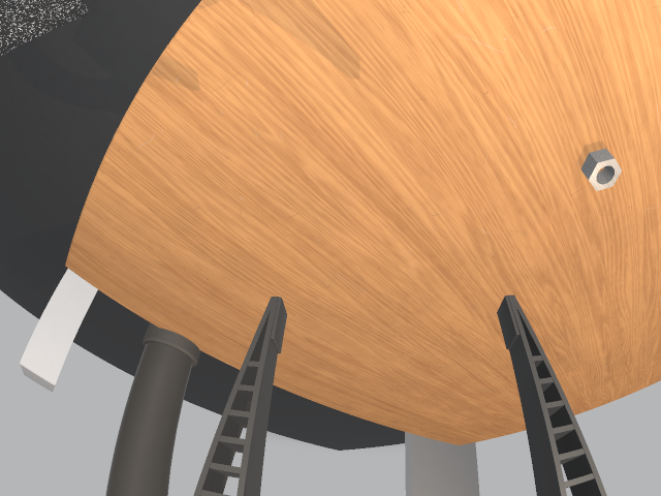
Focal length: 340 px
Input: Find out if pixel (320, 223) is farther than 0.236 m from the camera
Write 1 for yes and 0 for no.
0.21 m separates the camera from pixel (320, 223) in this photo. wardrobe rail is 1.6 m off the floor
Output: 0
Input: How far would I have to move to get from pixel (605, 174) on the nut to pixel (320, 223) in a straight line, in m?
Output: 0.179
